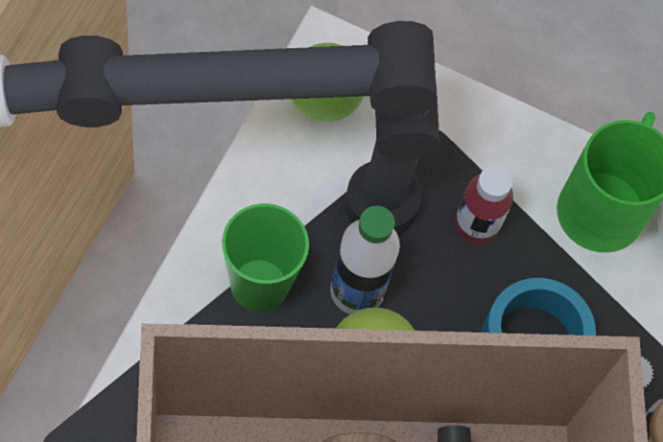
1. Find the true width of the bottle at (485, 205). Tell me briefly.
roughly 4cm
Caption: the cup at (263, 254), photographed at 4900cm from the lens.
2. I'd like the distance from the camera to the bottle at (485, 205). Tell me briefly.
The camera is 151cm from the bottle at (485, 205).
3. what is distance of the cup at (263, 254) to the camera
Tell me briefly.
I think there's been a mix-up: it looks like 156cm, not 4900cm.
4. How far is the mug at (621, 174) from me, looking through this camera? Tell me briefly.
Around 160cm.
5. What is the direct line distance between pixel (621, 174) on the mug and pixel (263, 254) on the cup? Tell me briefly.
I get 36cm.
